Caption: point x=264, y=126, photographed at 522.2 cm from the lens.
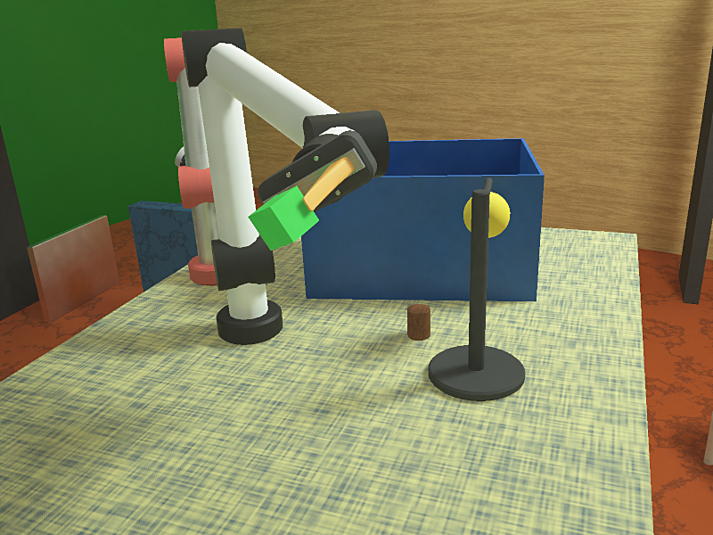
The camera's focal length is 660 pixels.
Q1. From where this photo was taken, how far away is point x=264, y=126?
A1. 522.2 cm

